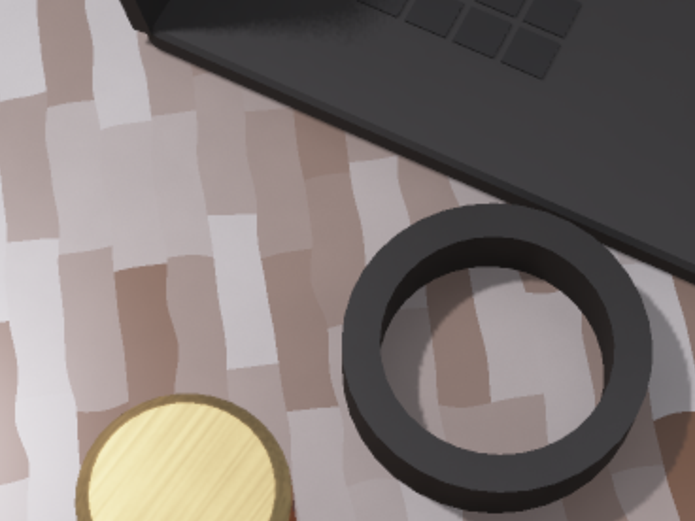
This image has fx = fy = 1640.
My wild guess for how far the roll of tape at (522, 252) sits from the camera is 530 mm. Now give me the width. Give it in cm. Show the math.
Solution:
Depth ≈ 52.8 cm
Endpoints: (342, 358), (650, 358)
Size in the image = 650 - 342 = 308 px
True size = depth · size in the image / focal length = 52.8 · 308 / 1640 = 9.9 cm
